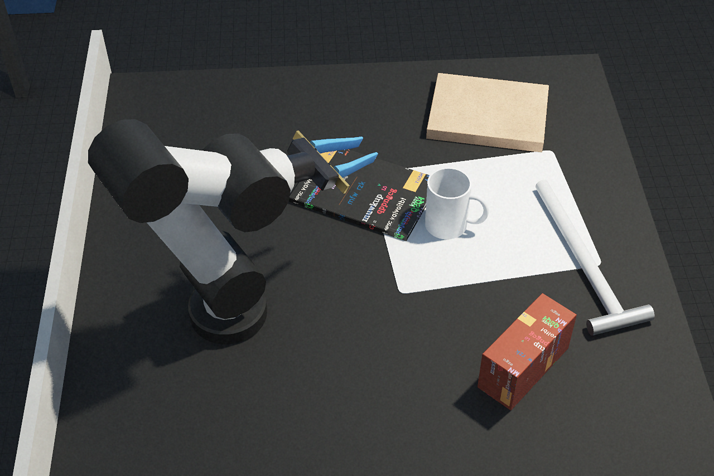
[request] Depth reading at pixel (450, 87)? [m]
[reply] approximately 2.11 m
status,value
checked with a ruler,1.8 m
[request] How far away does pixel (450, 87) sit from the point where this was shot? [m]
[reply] 1.8 m
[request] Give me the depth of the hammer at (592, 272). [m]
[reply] approximately 1.53 m
